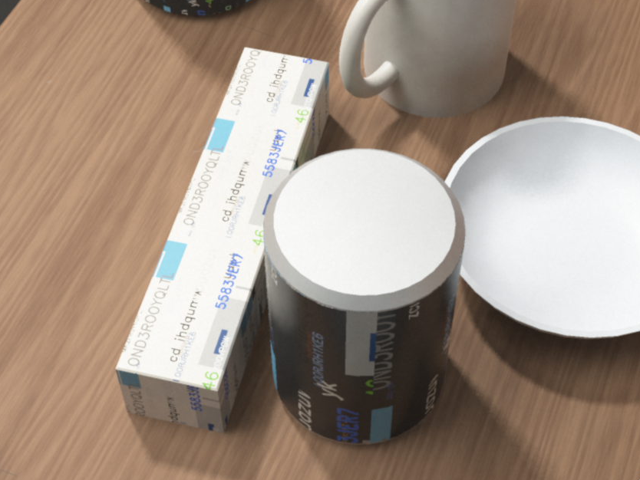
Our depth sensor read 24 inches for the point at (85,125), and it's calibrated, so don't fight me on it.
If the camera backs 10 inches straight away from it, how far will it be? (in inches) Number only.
34
